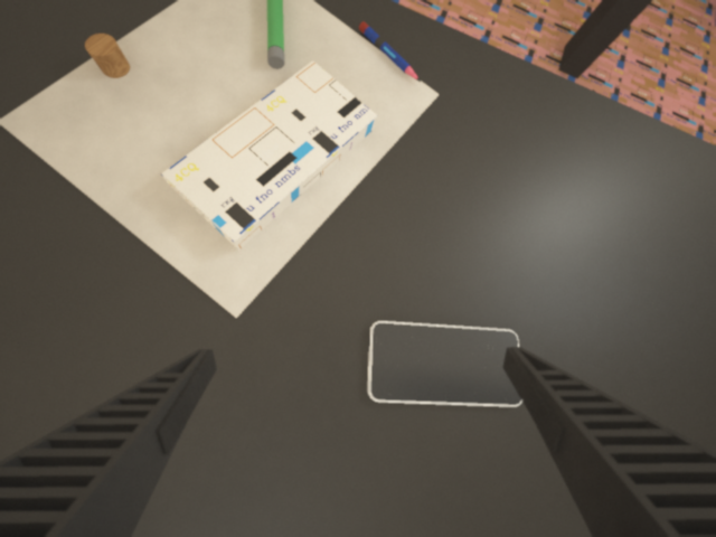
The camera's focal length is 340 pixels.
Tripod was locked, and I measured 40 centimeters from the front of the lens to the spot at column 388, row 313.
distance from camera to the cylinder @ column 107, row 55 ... 39.7 centimeters
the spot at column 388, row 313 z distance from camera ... 40 centimeters
